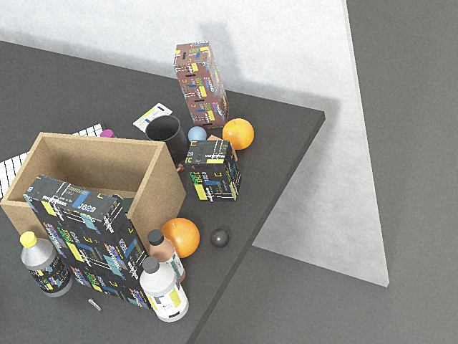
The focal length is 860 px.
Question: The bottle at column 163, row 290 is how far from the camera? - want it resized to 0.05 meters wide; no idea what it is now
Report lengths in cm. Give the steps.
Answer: Real span ~ 6.7 cm
Opposite edges: (146, 296), (178, 280)
Span in pixels = sqrt((178 - 146)**2 + (296 - 280)**2) = 36 px
Distance = focal length * real span / span in pixels = 860 * 6.7 / 36 = 160.1 cm
